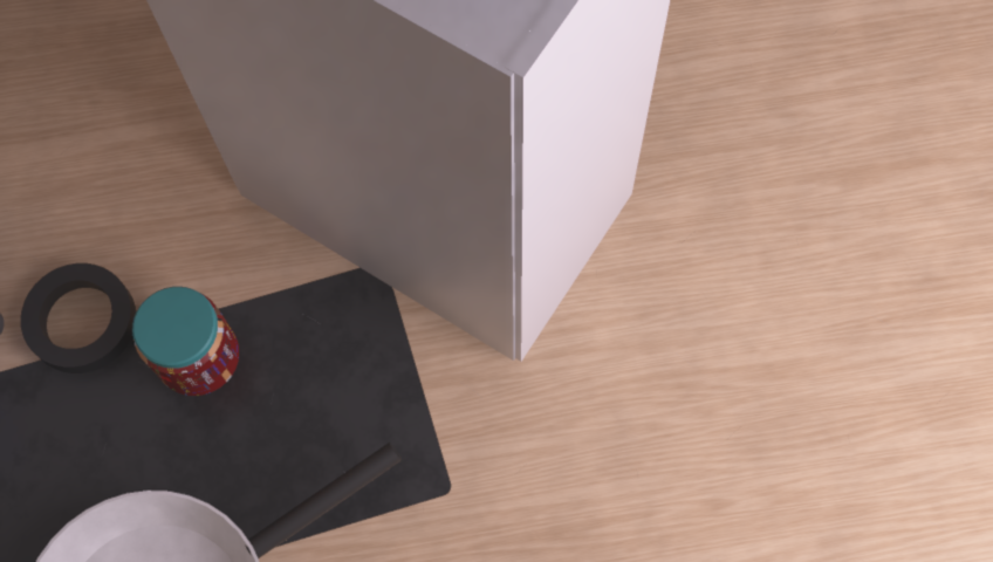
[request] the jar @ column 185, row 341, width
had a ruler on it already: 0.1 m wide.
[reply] 0.1 m
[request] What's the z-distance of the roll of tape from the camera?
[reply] The camera is 1.17 m from the roll of tape.
